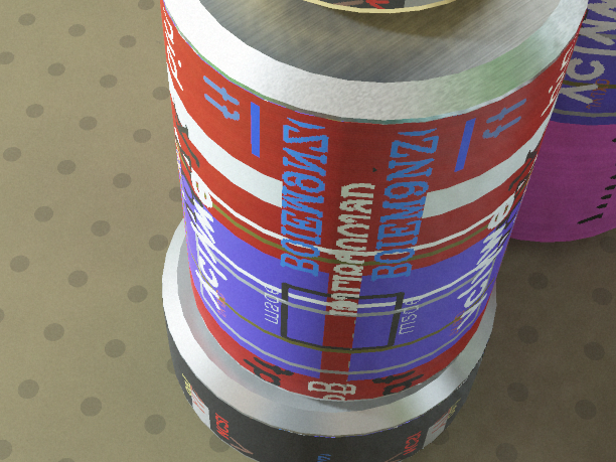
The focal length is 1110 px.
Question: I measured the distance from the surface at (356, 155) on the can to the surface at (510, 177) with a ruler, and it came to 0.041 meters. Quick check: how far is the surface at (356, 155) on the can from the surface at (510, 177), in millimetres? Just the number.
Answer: 41

